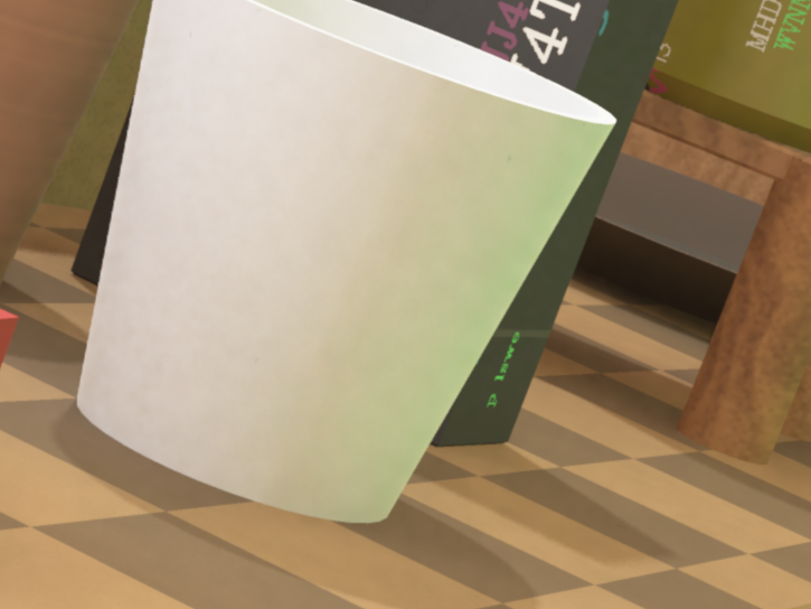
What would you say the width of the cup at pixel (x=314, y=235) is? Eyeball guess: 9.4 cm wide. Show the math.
Depth ≈ 63.4 cm
Endpoints: (119, 182), (498, 324)
Size in pixels = √((498 − 119)² + (324 − 182)²) = 405 px
Focal length ≈ 3580 px
Actual size = depth × size in pixels ÷ focal length = 63.4 × 405 ÷ 3580 = 7.2 cm
